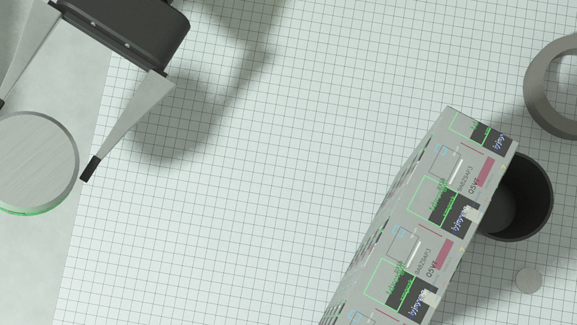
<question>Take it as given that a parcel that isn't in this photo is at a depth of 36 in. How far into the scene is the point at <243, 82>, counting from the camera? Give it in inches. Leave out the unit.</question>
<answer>34.7</answer>
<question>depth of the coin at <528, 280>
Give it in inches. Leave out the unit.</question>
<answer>33.2</answer>
